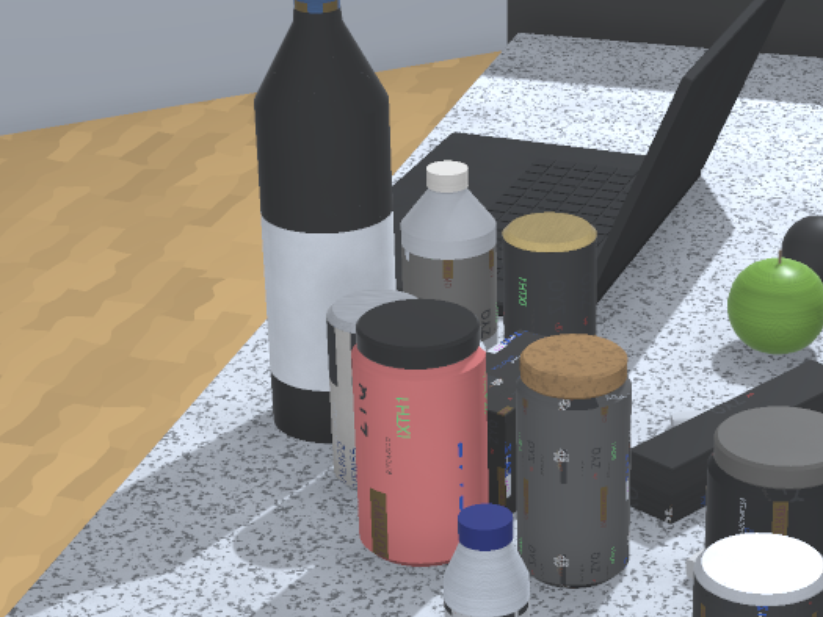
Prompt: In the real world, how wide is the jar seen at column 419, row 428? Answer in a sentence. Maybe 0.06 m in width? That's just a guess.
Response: Edge to edge, the jar seen at column 419, row 428 spans 0.08 m.

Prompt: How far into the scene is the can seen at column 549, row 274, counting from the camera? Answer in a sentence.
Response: Seen from the camera, the can seen at column 549, row 274 lies at a depth of 1.66 m.

